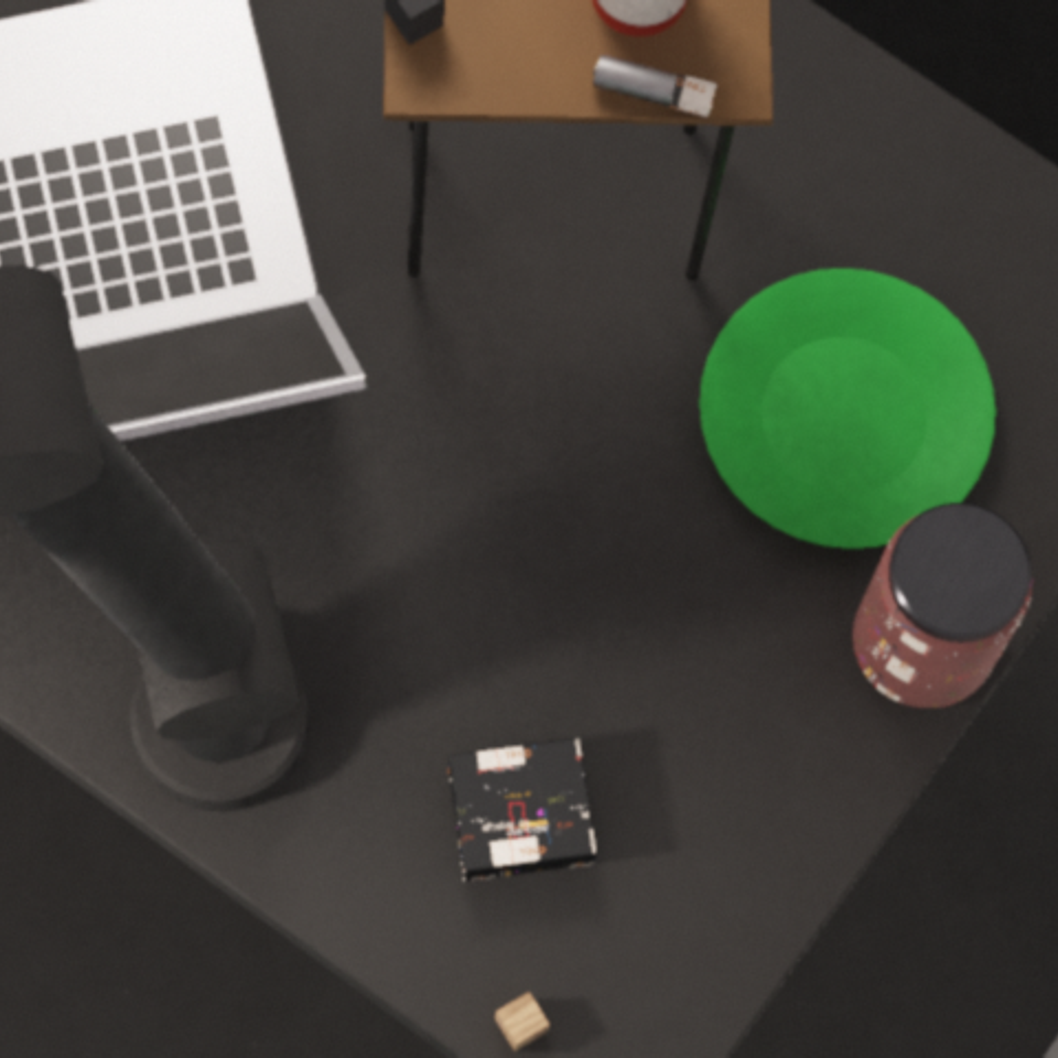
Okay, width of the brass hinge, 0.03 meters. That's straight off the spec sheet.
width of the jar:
0.08 meters
